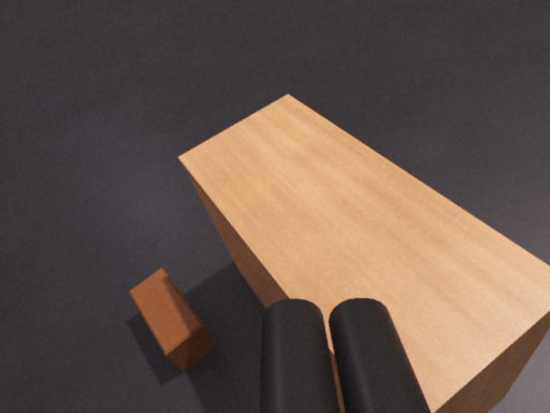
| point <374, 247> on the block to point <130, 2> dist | 60.7 cm |
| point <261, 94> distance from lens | 33.4 cm |
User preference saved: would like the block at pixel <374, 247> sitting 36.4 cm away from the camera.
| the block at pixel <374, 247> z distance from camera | 10.9 cm |
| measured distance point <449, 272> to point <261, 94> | 26.6 cm |
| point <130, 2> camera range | 57.5 cm |
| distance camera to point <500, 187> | 21.7 cm |
